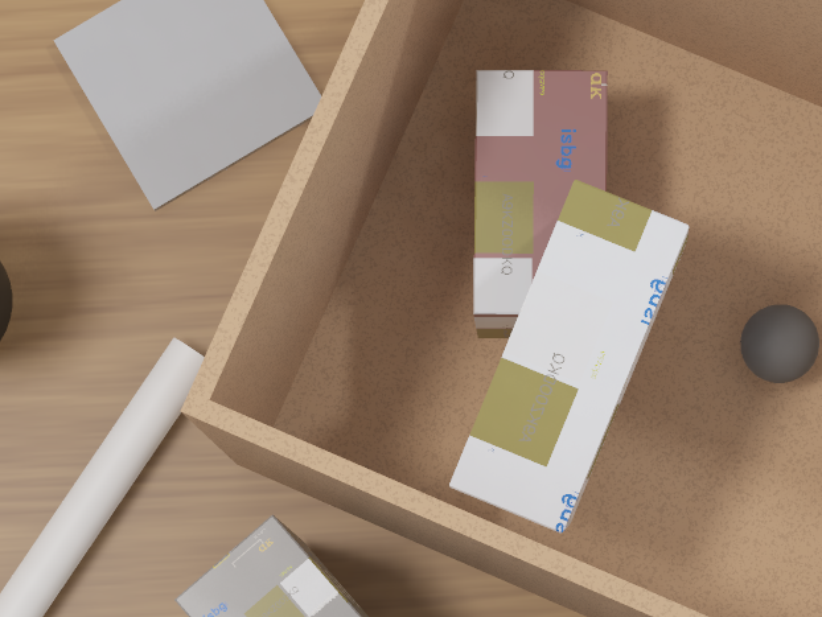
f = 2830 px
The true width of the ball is 4 cm.
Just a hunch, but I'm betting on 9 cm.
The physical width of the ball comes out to 4 cm.
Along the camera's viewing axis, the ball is 141 cm out.
